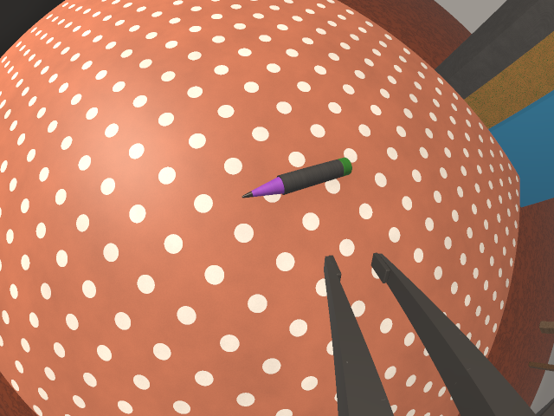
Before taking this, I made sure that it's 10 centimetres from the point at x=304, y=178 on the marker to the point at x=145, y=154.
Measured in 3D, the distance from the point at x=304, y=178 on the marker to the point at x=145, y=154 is 10 centimetres.
